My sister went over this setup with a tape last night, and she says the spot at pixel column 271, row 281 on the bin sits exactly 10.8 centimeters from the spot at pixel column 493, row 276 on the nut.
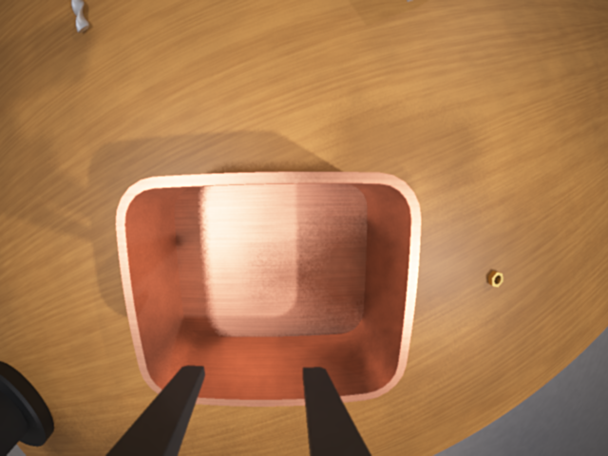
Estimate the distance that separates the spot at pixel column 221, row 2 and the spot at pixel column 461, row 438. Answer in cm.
~28.1 centimeters
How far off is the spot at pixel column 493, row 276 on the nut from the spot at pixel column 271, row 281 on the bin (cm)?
10.8 centimeters
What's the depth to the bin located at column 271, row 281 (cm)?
~12.5 centimeters
